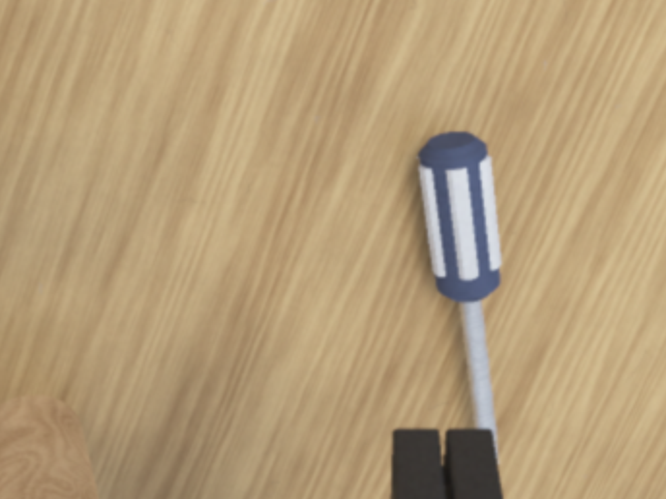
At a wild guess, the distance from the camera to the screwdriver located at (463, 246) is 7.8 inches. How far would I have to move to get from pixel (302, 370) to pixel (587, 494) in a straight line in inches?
5.2 inches.

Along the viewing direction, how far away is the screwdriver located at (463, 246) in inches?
10.1 inches.

